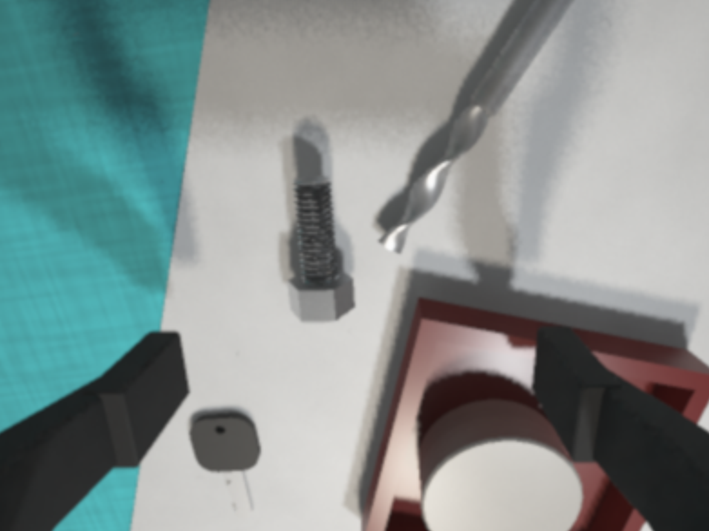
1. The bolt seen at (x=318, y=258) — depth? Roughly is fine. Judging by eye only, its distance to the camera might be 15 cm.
roughly 13 cm
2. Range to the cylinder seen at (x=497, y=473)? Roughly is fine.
roughly 14 cm
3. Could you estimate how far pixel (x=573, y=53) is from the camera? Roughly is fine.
roughly 12 cm
